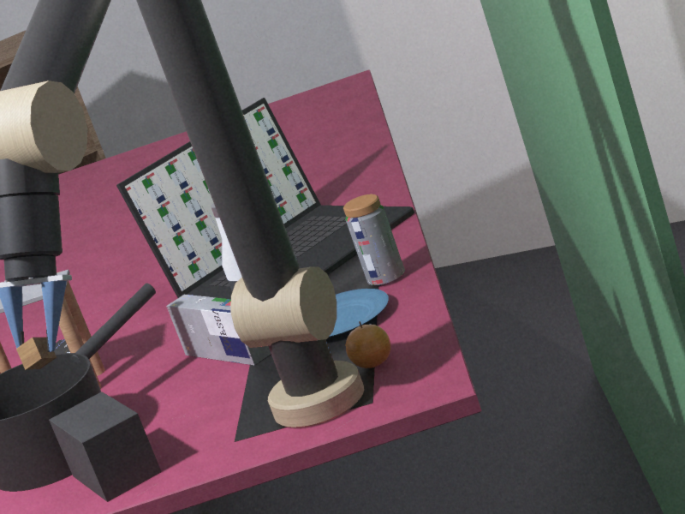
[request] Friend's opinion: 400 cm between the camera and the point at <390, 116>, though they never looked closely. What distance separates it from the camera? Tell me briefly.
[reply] That's 518 cm.
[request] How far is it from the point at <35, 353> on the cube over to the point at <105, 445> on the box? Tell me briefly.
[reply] Estimated: 48 cm.
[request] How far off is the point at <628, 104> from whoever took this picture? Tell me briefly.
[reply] The point at <628, 104> sits about 226 cm away.
